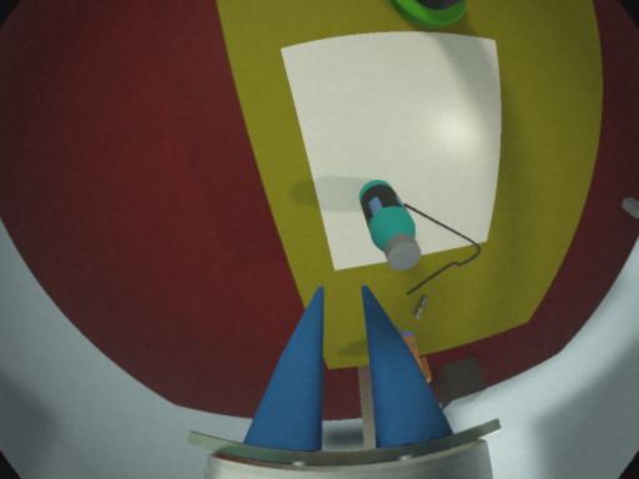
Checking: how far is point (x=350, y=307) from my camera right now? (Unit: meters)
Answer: 0.407 meters
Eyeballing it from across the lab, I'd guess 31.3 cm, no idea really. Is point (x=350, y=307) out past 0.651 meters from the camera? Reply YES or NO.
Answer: NO
